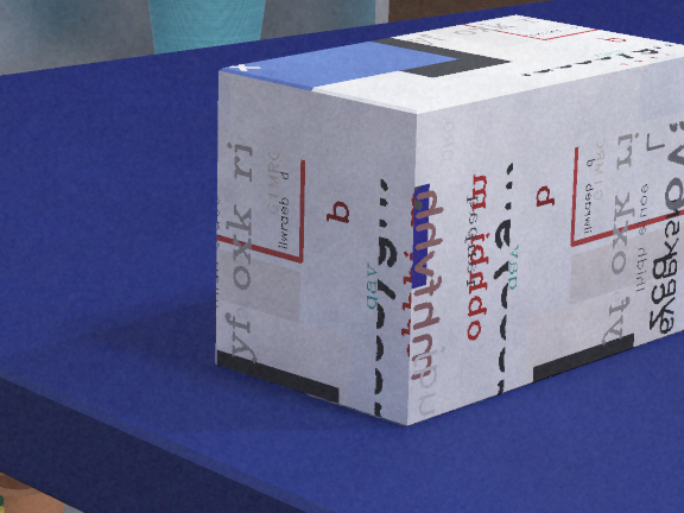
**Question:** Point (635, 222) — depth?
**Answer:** 68.9 centimeters

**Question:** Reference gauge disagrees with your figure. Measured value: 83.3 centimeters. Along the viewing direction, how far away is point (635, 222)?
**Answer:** 83.3 centimeters

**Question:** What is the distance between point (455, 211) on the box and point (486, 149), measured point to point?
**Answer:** 2.2 centimeters

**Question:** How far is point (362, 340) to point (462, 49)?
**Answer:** 11.4 centimeters

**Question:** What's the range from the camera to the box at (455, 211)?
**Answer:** 76.3 centimeters

